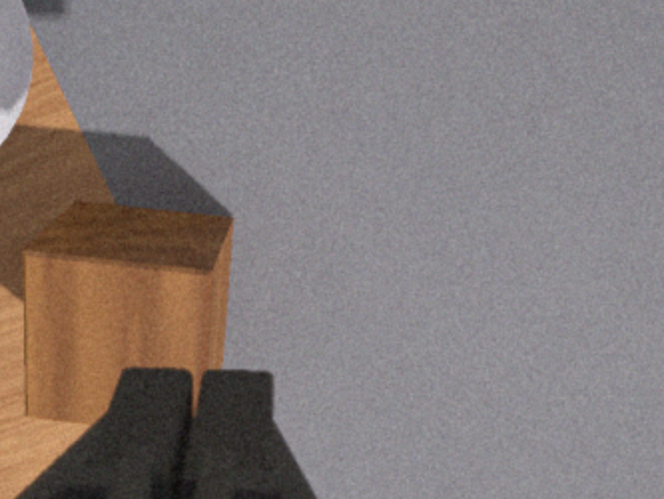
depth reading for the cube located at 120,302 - 171 mm
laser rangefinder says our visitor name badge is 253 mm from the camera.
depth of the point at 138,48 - 192 mm
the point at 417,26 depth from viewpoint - 191 mm
